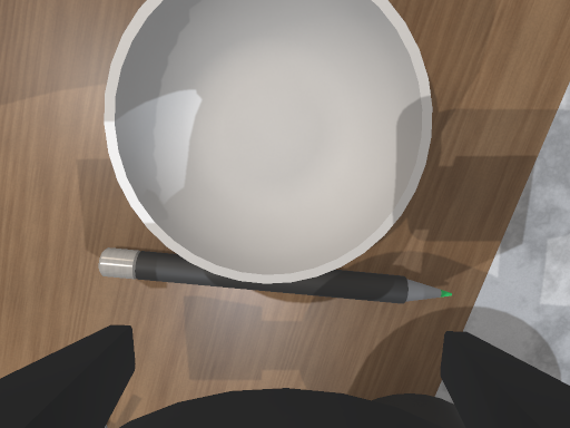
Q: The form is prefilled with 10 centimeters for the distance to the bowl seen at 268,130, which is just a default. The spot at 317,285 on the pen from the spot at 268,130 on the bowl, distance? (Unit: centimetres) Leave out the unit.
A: 6.1
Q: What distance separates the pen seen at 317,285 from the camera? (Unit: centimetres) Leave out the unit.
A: 14.3
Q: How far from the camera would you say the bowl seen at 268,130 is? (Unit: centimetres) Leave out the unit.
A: 13.7
